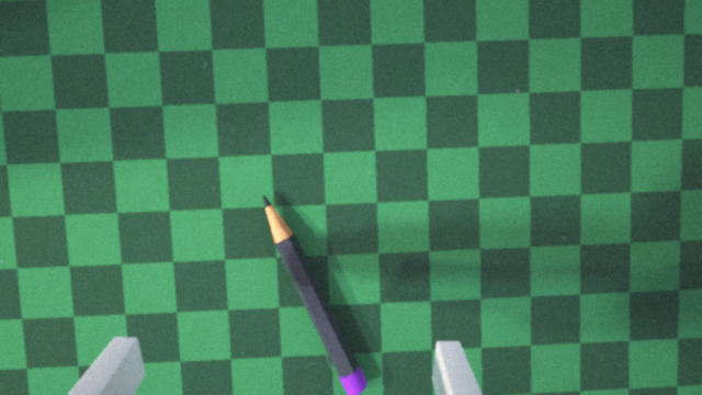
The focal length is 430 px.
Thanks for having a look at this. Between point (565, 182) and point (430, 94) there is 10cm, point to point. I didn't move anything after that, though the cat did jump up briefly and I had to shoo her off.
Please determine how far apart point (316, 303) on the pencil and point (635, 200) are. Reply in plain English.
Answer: As the crow flies, point (316, 303) on the pencil to point (635, 200) is 20.8cm.
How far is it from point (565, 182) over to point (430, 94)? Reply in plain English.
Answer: The Euclidean distance from point (565, 182) to point (430, 94) measures 10cm.
